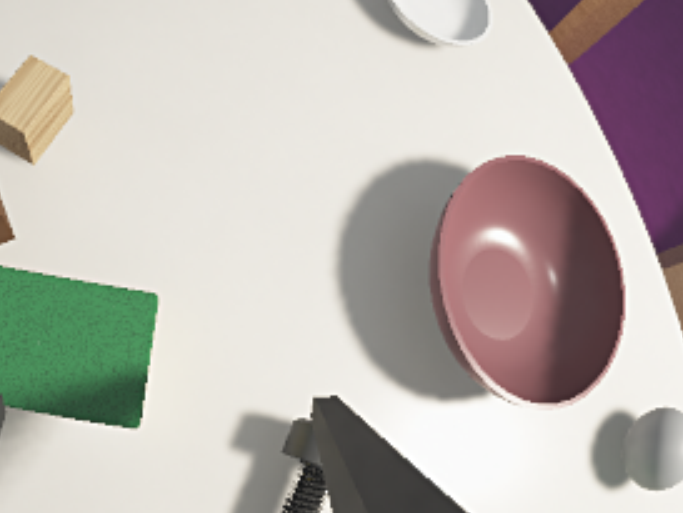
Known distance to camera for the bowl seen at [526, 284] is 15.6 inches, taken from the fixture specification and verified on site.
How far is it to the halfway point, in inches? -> 7.8
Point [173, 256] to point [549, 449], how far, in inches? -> 11.5
